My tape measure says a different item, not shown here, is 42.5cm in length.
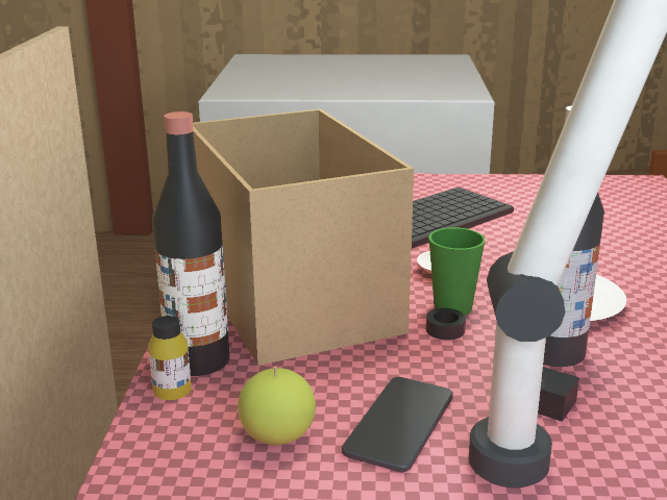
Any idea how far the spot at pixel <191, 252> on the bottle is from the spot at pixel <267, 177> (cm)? 34.3cm
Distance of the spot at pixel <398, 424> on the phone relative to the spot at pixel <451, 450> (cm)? 6.2cm
